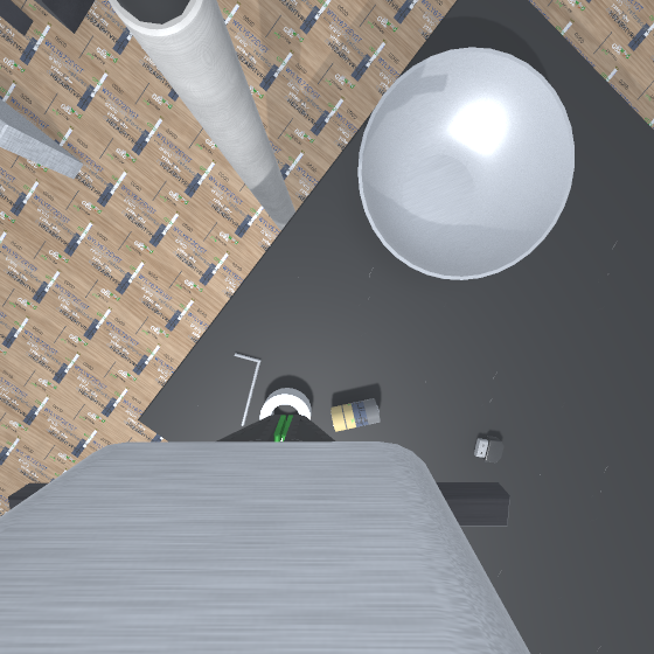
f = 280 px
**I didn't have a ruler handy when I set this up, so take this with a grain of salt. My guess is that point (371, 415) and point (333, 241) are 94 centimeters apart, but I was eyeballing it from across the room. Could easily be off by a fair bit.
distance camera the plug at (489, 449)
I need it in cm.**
That's 31.6 centimeters.

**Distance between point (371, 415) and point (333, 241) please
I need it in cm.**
Straight line: 18.9 centimeters.

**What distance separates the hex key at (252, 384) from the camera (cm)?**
I'd say 31 centimeters.

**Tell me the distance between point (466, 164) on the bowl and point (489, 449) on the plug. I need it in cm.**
Around 30.9 centimeters, point to point.

